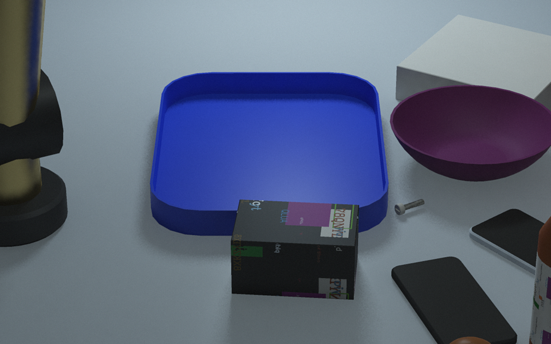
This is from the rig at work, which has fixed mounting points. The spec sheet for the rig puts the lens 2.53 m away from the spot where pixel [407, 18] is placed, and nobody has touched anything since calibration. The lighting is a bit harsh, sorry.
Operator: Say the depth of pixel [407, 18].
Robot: The depth is 2.53 m.
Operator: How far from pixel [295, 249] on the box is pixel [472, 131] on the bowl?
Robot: Straight line: 0.44 m.
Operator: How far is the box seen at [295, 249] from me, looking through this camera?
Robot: 1.85 m from the camera.
